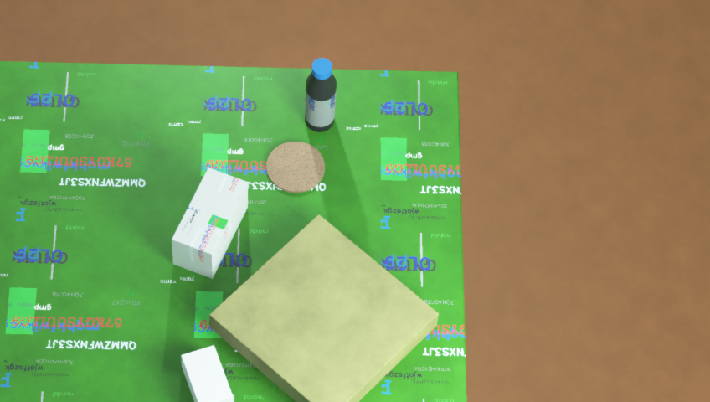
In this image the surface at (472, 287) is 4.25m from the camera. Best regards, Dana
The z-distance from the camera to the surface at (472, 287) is 4.25m.
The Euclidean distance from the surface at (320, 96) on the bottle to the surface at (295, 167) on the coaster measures 0.12m.
